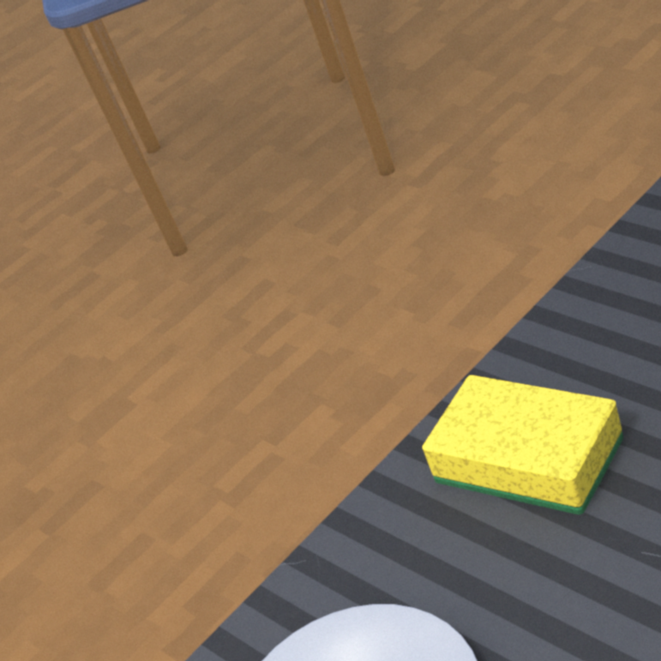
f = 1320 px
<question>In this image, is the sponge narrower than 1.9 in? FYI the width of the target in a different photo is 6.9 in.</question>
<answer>nope</answer>
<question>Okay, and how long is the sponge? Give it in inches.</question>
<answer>4.4 in</answer>
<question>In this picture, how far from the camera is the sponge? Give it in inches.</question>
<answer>31.5 in</answer>
